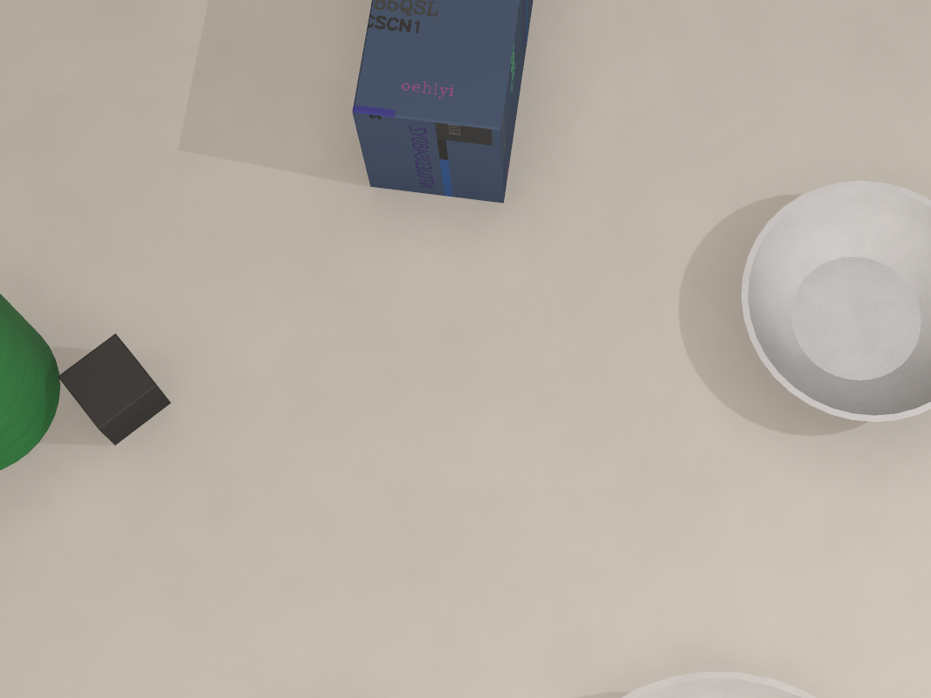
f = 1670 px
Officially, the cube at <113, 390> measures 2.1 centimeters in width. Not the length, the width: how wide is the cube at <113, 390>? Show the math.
Actual size ≈ 2.1 cm (as stated)
There's nothing to calculate: the width is 2.1 cm.
